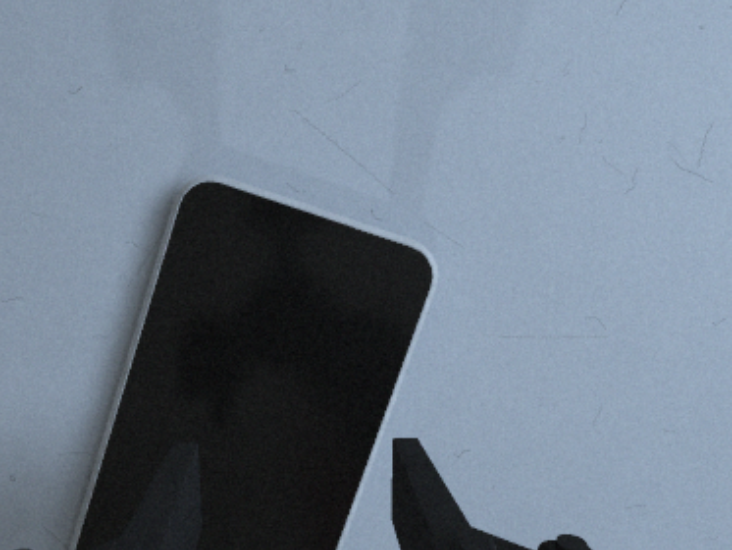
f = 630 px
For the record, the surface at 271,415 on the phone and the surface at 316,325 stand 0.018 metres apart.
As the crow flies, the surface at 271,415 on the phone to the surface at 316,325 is 0.018 metres.
